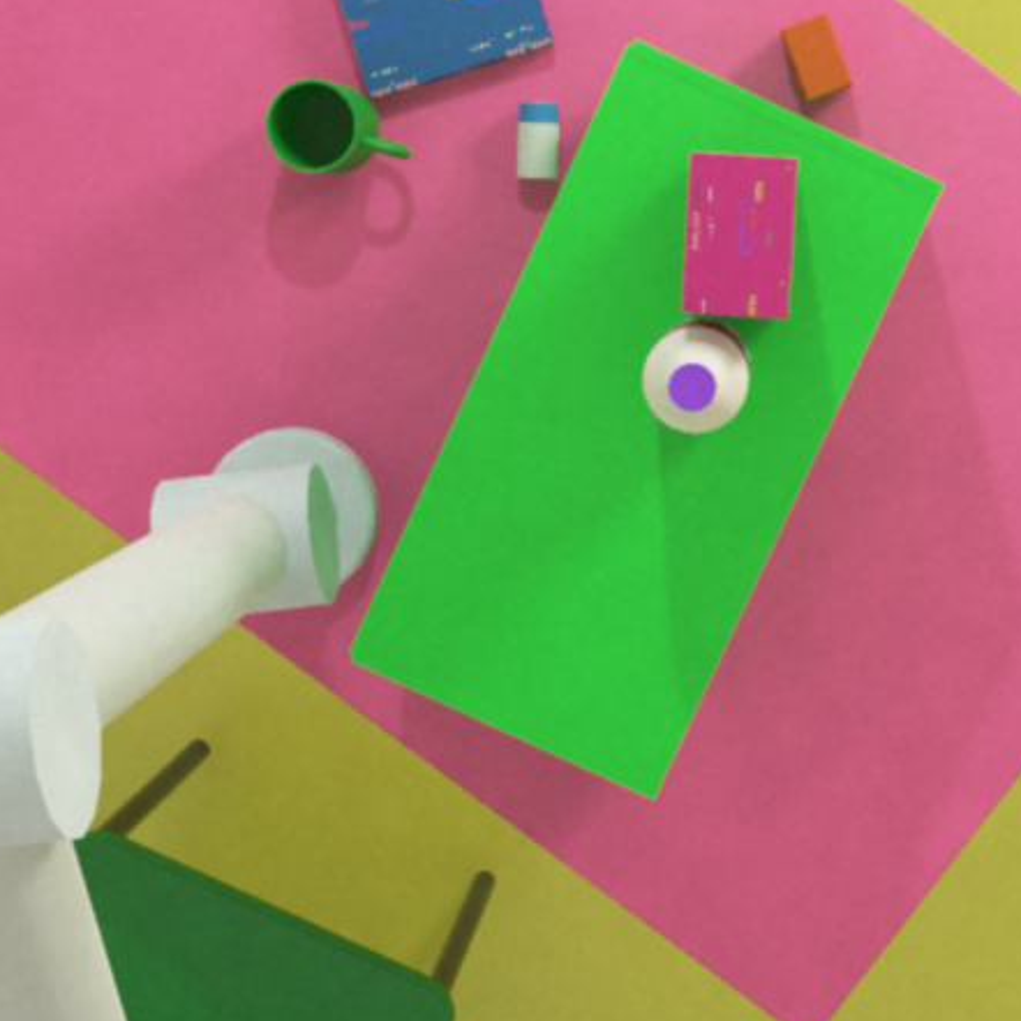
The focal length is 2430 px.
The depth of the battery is 1.97 m.
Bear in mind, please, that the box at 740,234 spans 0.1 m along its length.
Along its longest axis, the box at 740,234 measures 0.1 m.
